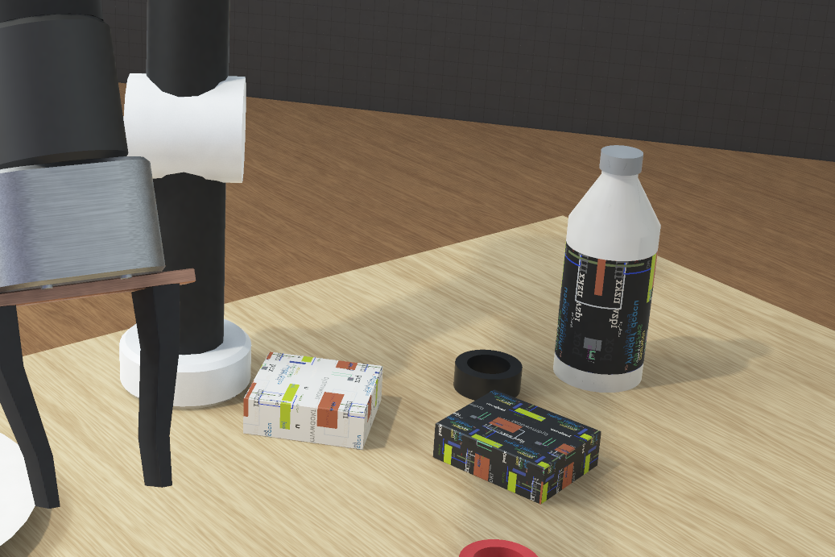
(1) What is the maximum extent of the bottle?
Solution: 7.2 inches.
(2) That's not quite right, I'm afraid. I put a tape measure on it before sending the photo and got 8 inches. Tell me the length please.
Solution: 8 inches.
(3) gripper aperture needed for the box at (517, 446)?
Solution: 4.3 inches.
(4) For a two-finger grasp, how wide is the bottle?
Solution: 2.8 inches.
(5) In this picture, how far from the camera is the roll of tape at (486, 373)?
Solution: 49.3 inches.
